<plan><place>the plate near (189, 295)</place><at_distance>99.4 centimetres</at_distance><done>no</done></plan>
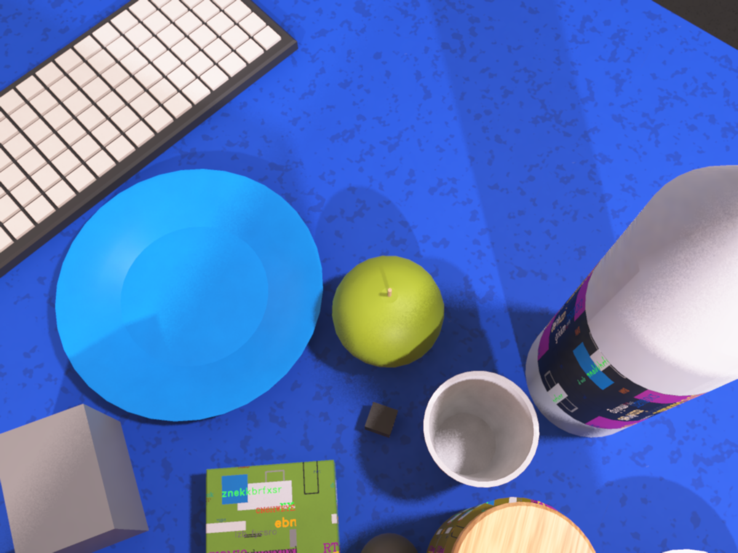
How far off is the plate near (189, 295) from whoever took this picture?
Estimated at 54.4 centimetres.

